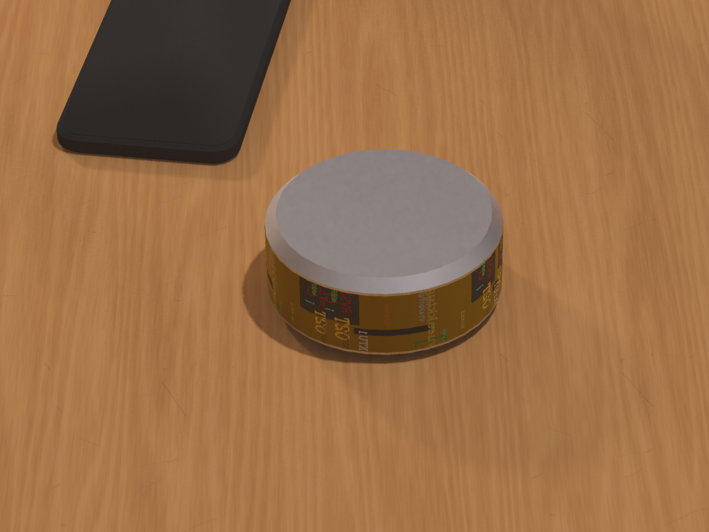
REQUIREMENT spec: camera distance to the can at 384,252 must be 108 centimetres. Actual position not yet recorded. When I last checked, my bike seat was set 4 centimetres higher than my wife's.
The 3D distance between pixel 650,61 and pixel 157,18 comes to 20 centimetres.
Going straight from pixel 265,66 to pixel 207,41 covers 3 centimetres.
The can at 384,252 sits 97 centimetres from the camera.
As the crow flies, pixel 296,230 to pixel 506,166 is 12 centimetres.
